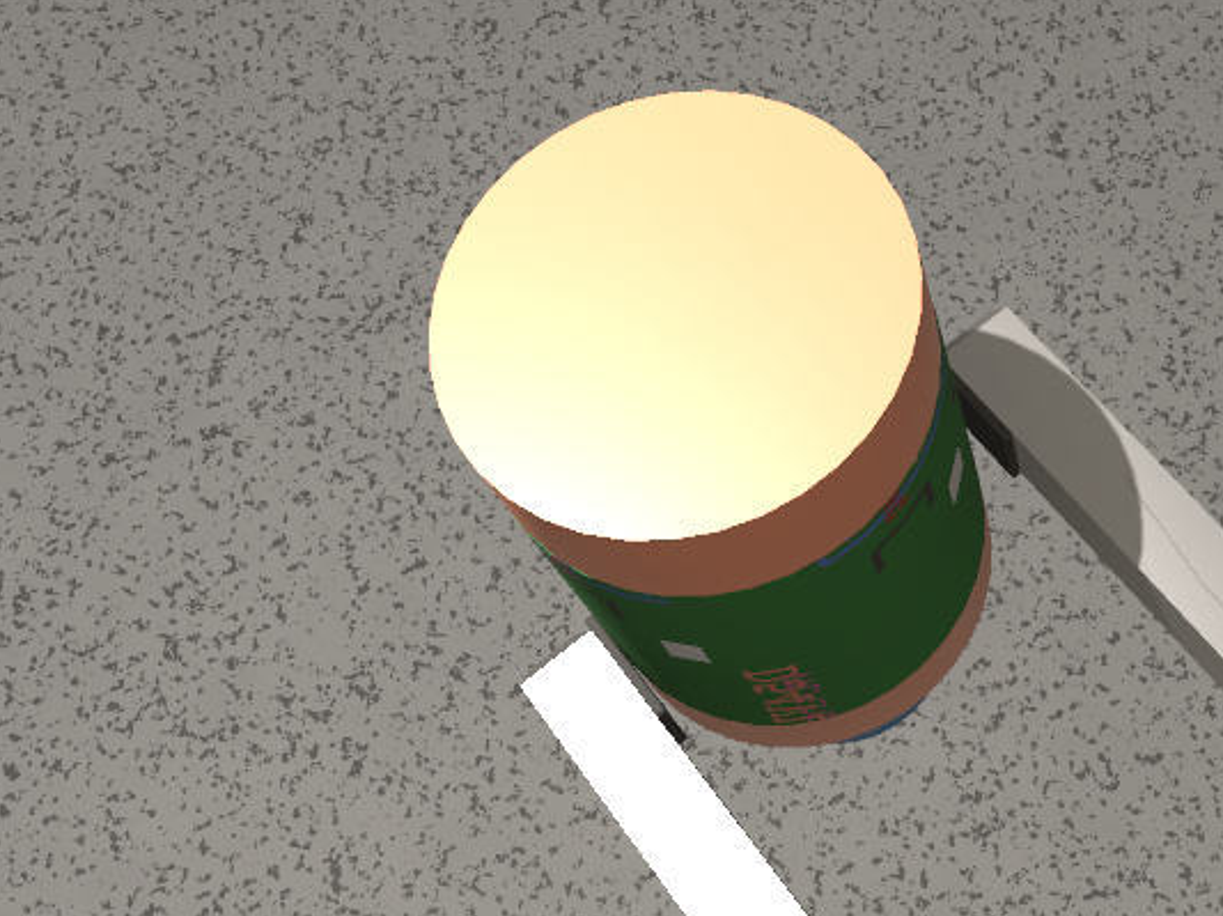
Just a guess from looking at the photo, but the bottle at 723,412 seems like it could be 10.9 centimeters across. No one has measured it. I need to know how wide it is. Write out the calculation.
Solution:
Depth ≈ 19.6 cm
Endpoints: (553, 563), (923, 273)
Size in pixels = √((923 − 553)² + (563 − 273)²) = 470 px
Focal length ≈ 2060 px
True size = depth × size in pixels / focal length = 19.6 × 470 / 2060 = 4.5 cm
